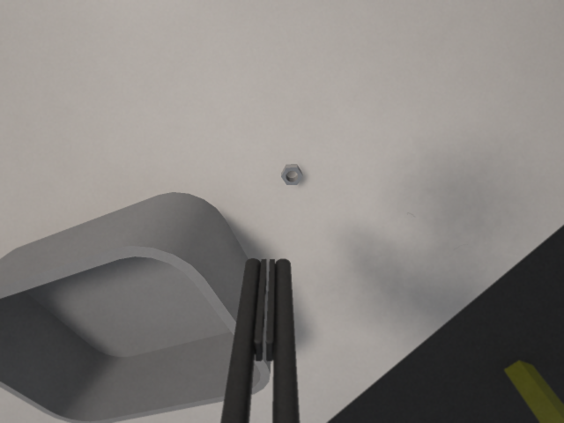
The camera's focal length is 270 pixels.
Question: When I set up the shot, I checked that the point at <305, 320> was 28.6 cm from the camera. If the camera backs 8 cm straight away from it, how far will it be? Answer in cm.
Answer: 36.6 cm.

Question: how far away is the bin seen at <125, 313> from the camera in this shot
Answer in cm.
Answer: 27.8 cm.

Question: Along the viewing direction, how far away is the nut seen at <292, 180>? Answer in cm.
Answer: 20 cm.

